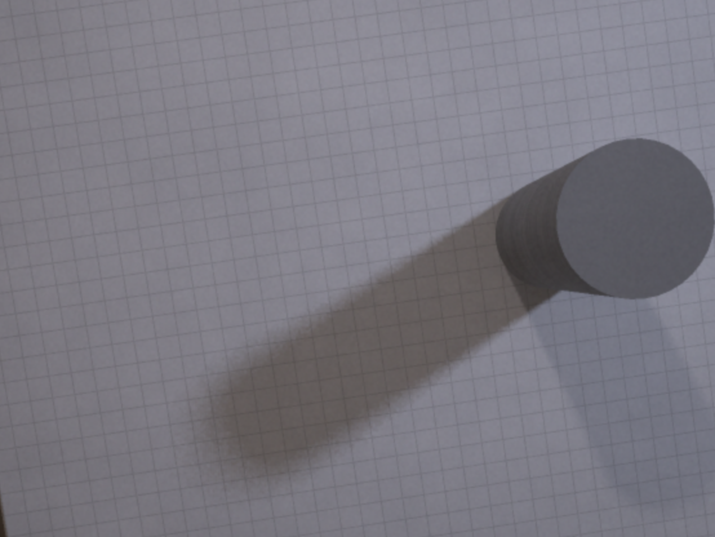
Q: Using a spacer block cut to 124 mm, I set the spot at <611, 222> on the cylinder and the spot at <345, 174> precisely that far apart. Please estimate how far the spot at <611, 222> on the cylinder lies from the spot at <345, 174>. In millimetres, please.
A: 124 mm
